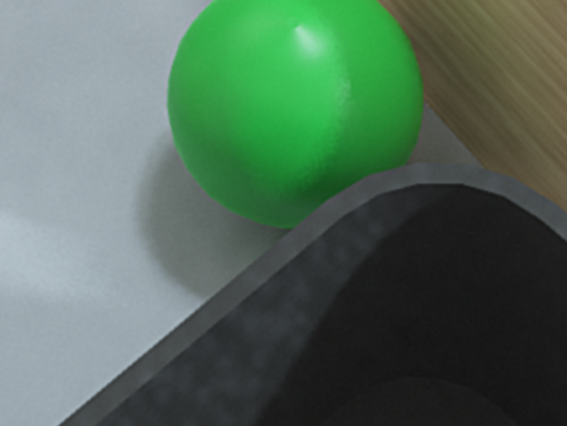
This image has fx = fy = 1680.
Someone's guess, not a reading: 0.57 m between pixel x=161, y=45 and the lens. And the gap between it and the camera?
0.414 m
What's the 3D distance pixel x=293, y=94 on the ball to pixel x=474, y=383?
0.074 m
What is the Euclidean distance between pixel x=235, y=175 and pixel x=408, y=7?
0.063 m
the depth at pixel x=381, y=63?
0.349 m
